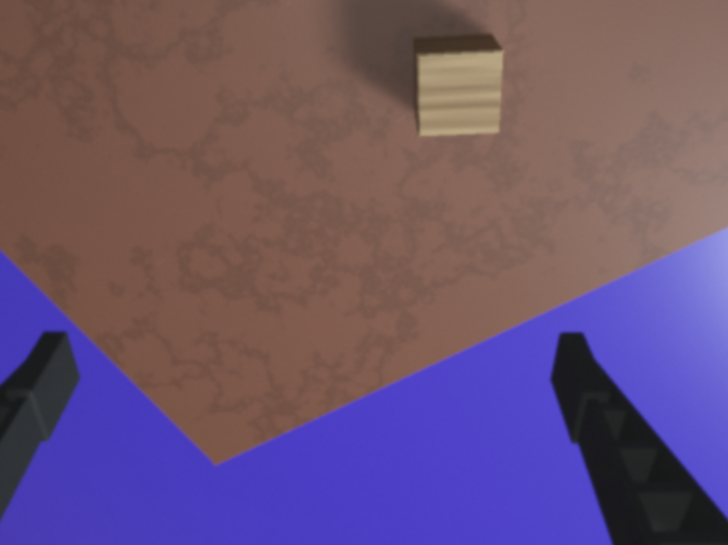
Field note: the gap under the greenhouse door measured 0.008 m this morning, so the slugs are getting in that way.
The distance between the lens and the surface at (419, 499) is 0.504 m.
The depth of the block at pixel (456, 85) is 0.308 m.
